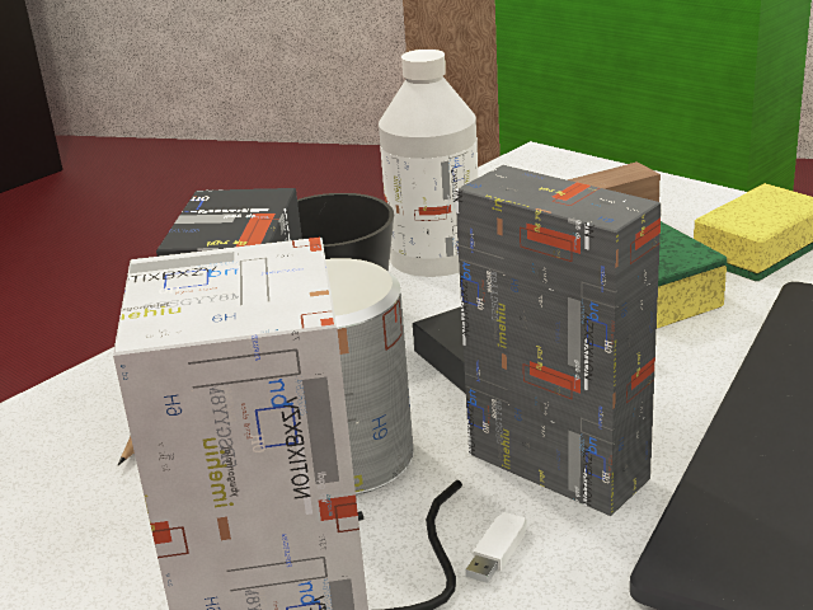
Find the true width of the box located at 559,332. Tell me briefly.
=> 4 inches, roughly.
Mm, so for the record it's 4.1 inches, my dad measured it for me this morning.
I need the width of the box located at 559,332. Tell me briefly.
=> 4.1 inches
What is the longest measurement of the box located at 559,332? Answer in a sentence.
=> It's 6.7 inches long.
